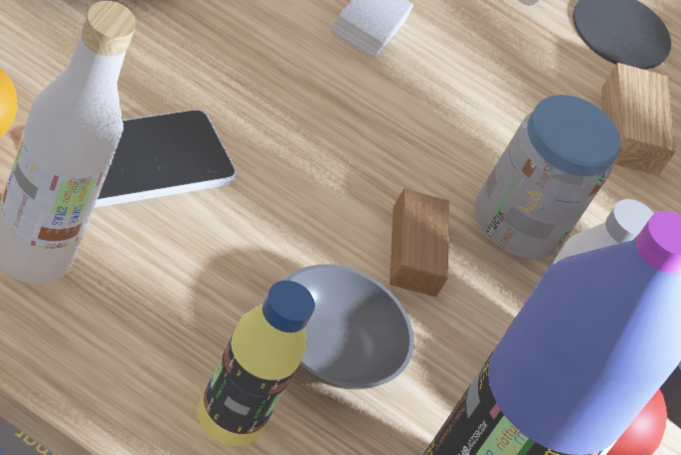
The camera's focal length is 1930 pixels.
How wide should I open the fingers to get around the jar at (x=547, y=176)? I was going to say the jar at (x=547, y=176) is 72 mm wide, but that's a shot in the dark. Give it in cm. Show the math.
Distance ≈ 138.4 cm
Opposite edges: (506, 148), (588, 204)
Size in the image = sqrt((588 - 506)^2 + (204 - 148)^2) = 99 px
Real size = distance * size in the image / focal length = 138.4 * 99 / 1930 = 7.1 cm
